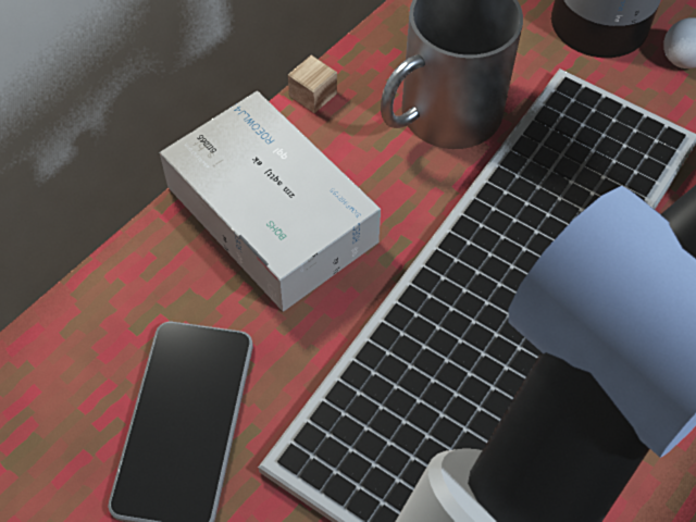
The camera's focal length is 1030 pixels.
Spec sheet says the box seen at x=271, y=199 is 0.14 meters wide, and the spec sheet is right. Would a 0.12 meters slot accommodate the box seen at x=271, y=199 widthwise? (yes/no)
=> no
